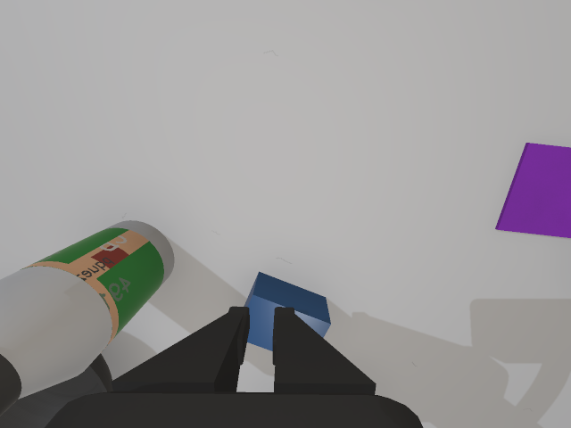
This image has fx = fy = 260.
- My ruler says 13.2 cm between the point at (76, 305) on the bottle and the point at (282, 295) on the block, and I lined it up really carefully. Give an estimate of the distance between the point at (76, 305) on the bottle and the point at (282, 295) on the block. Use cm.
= 13.2
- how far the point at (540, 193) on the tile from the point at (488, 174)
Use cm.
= 4.2
